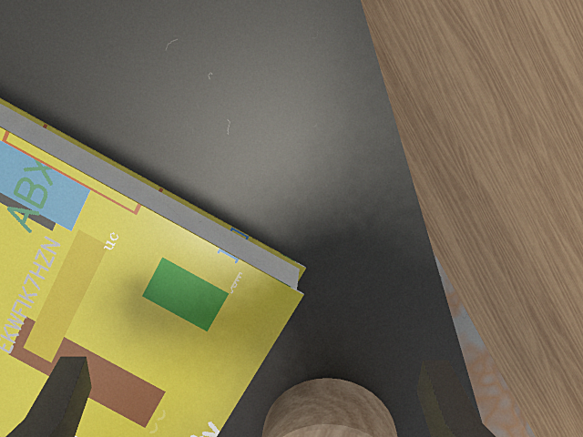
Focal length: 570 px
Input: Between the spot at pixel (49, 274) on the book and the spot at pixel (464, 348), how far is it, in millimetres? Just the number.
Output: 150
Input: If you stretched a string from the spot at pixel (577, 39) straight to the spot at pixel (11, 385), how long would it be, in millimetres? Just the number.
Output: 797
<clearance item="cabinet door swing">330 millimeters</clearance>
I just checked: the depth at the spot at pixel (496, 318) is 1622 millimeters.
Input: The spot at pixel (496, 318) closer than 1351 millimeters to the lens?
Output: No
